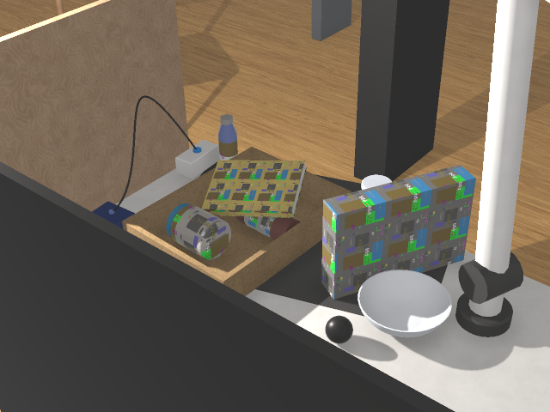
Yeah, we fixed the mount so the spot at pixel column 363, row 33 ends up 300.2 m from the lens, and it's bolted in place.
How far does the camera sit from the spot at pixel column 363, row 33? I think there's been a mix-up: it looks like 300.2 cm, not 300.2 m.
